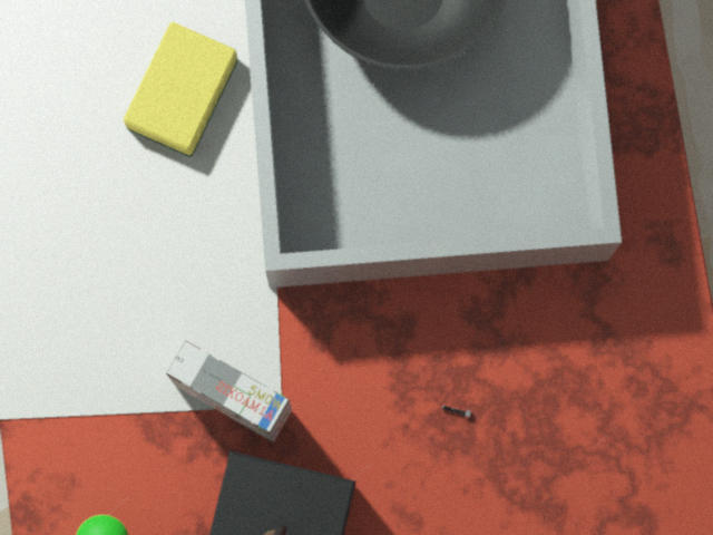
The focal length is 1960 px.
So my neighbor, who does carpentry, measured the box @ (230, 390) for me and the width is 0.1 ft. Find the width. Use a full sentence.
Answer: The box @ (230, 390) has a width of 0.1 ft.
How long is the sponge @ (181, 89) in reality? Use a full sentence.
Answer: The longest visible dimension of the sponge @ (181, 89) is 0.3 ft.
